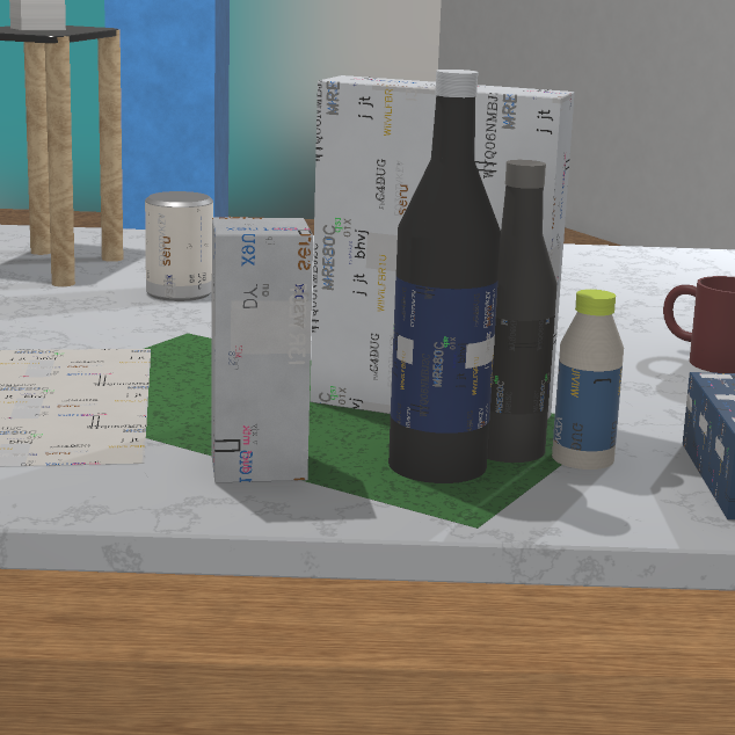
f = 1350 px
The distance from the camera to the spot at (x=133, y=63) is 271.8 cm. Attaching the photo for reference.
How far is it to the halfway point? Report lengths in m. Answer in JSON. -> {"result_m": 1.359}
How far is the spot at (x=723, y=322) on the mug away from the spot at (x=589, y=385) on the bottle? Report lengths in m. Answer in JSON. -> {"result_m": 0.254}
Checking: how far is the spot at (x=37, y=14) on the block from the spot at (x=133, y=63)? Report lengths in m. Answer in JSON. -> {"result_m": 1.528}
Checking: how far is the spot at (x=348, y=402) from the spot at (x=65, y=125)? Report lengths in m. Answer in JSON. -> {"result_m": 0.435}
